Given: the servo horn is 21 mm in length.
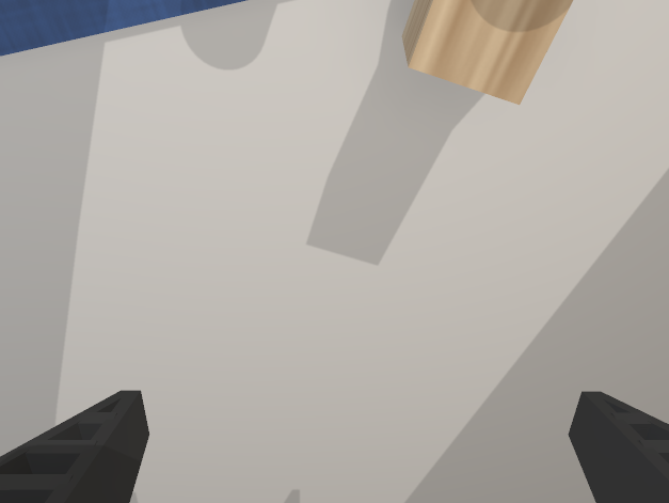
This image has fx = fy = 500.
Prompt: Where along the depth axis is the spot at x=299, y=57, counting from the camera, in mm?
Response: The camera is 198 mm from the spot at x=299, y=57.

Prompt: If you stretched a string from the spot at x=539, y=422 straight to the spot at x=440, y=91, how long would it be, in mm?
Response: It comes to 210 mm.

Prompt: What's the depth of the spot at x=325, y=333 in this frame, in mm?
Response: 276 mm from the camera.

